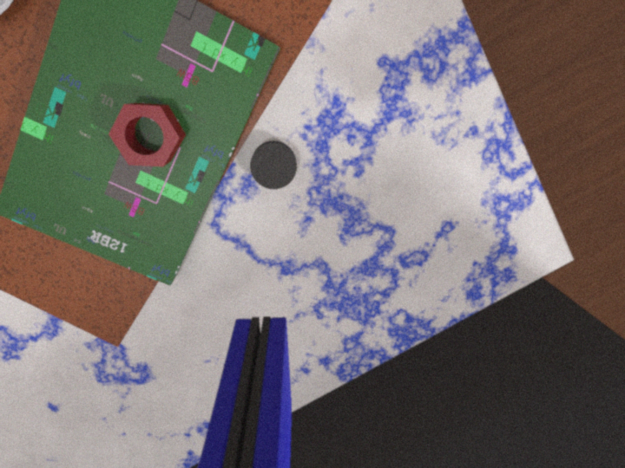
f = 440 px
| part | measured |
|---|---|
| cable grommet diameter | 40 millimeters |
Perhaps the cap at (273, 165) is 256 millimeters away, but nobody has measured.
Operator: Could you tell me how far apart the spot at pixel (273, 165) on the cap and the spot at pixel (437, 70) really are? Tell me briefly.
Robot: Around 136 millimeters, point to point.
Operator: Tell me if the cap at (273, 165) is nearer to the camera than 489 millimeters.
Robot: Yes
